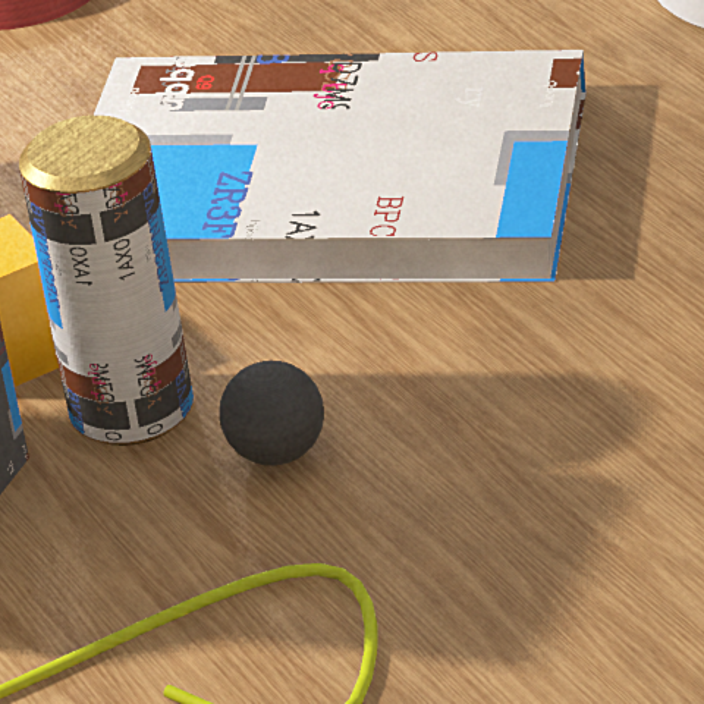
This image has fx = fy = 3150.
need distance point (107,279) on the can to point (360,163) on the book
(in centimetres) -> about 20 cm
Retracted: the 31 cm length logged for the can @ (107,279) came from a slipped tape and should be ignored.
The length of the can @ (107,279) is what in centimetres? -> about 14 cm
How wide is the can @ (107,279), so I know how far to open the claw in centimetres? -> about 5 cm
